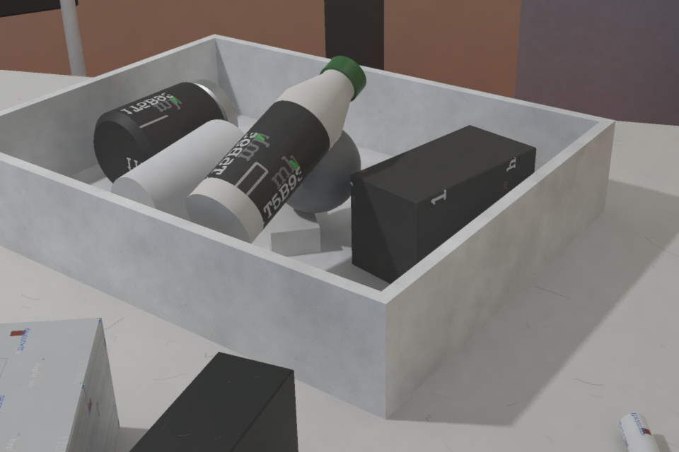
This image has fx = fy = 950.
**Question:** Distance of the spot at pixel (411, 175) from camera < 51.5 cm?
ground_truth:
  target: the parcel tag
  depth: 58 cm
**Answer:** No

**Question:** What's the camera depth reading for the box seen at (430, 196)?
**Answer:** 59.5 cm

